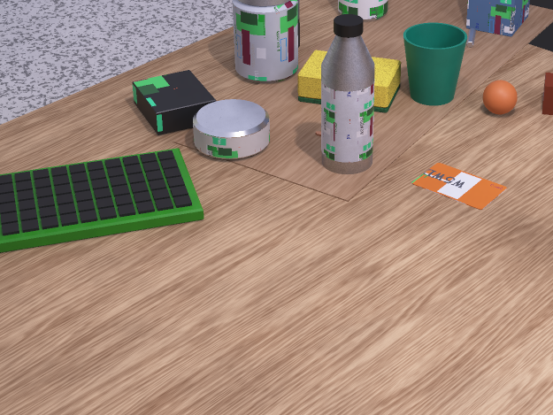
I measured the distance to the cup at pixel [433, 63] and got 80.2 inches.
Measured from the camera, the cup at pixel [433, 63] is 80.2 inches away.
